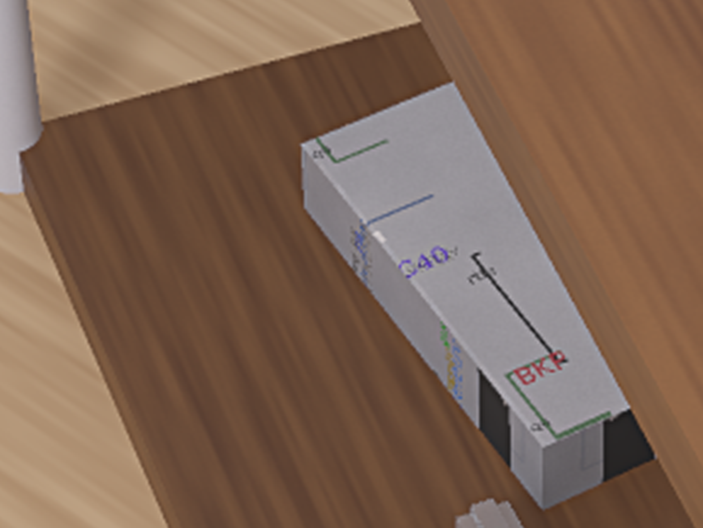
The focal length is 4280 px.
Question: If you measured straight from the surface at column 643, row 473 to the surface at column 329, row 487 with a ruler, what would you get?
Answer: 66 millimetres.

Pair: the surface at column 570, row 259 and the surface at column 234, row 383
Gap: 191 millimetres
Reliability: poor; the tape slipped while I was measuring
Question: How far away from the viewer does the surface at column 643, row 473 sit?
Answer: 899 millimetres.

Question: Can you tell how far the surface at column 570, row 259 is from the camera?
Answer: 542 millimetres.

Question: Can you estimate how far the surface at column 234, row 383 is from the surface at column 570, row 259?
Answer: 383 millimetres.

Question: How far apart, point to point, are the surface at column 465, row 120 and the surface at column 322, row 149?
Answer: 33 millimetres.

